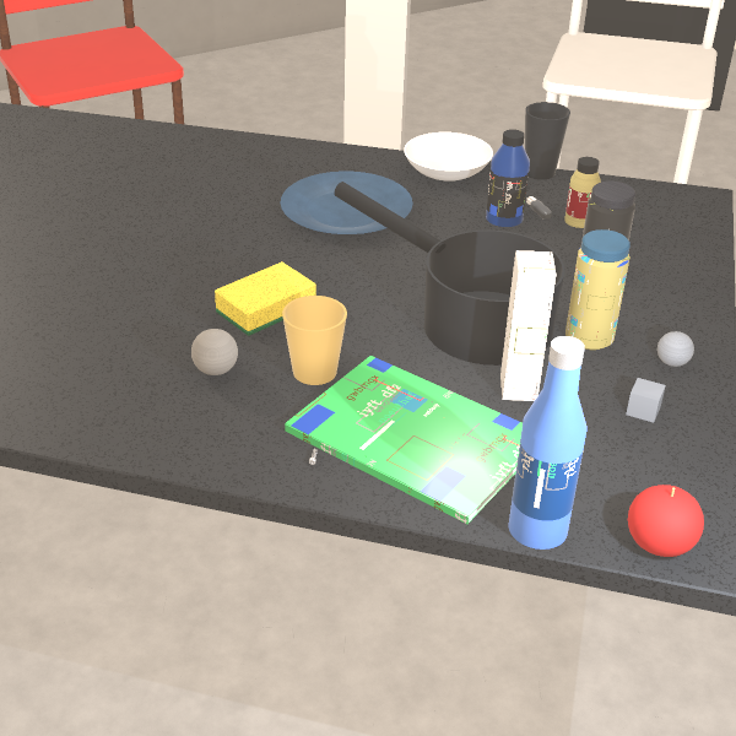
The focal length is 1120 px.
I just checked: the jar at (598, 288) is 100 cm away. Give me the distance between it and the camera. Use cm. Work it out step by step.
Distance from the camera = 100.0 cm (your figure)
Answer: 100.0 cm
